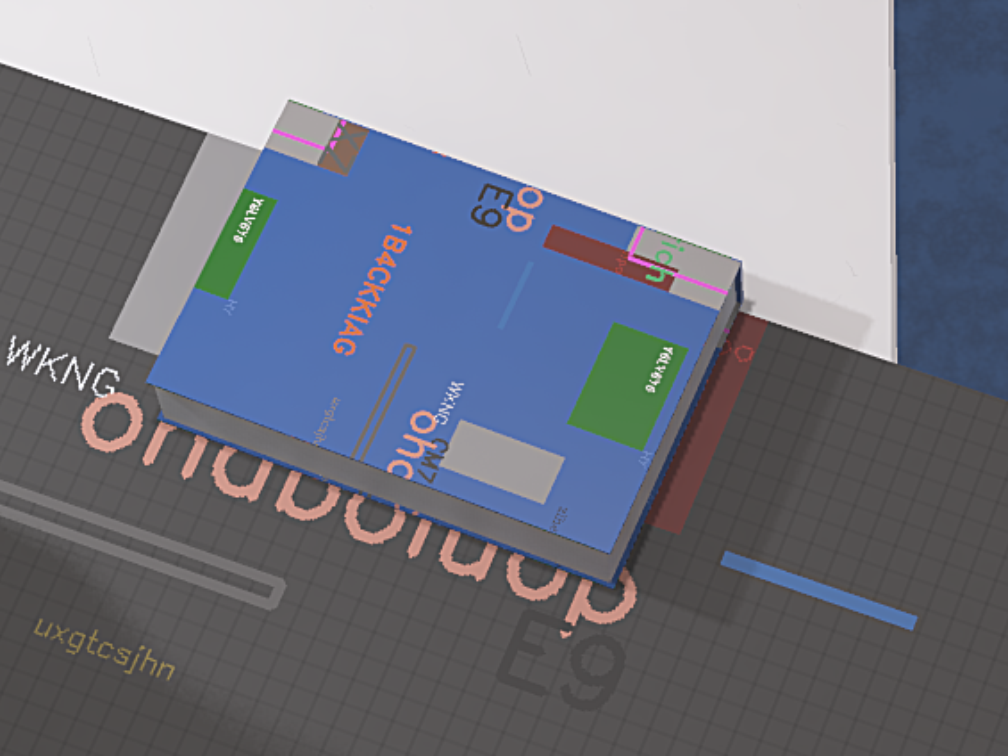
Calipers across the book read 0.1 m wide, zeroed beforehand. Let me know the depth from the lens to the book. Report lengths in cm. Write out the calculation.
Real size ≈ 10.0 cm (from the question)
Opposite edges: (383, 504), (505, 176)
Apparent size = √((505 - 383)² + (504 - 176)²) = 350 px
Focal length ≈ 4920 px
Distance = focal length × real size / apparent size = 4920 × 10.0 / 350 = 140.6 cm
